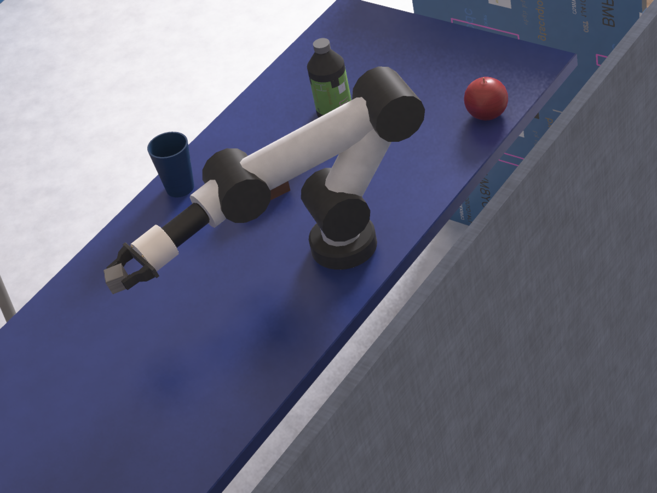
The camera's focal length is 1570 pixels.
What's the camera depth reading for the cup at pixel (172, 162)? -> ~2.75 m
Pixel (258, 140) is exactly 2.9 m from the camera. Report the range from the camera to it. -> 2.9 m
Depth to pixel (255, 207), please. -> ~2.53 m
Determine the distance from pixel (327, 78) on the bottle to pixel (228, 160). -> ~0.38 m
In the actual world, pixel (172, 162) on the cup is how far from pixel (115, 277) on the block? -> ~0.35 m
